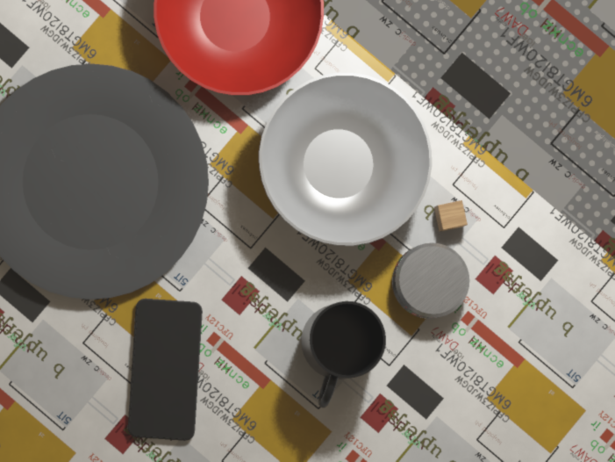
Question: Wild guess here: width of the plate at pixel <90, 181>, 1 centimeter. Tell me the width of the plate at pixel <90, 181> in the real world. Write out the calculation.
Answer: Depth ≈ 353.4 cm
Edges: (7, 98), (173, 264)
Size in pixels = √((173 − 7)² + (264 − 98)²) = 235 px
Focal length ≈ 3090 px
Actual size = depth × size in pixels / focal length = 353.4 × 235 / 3090 = 26.9 cm
